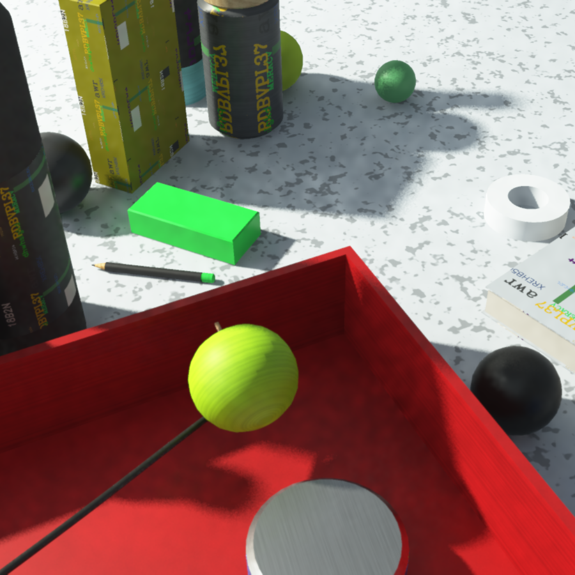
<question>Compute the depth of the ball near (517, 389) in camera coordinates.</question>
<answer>I'd say 20.7 inches.</answer>
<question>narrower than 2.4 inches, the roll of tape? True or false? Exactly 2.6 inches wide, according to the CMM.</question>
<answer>false</answer>
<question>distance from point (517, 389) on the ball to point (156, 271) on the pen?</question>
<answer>I get 11.9 inches.</answer>
